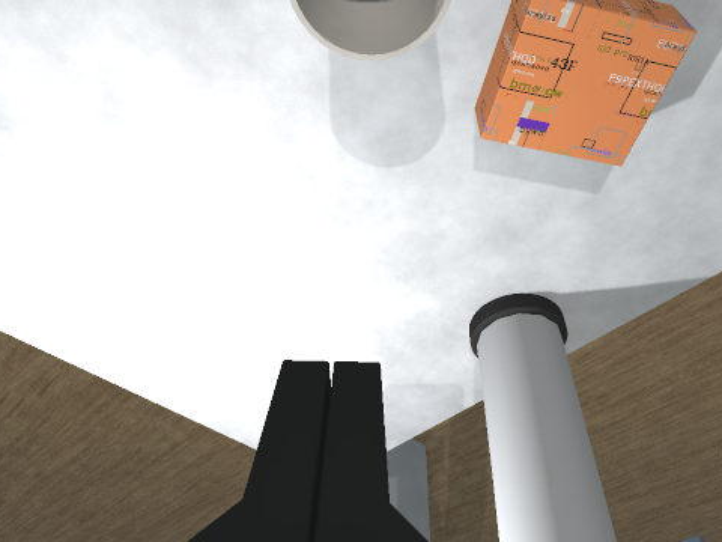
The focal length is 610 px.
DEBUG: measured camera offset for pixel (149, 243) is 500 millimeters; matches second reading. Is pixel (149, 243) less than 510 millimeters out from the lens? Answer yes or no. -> yes
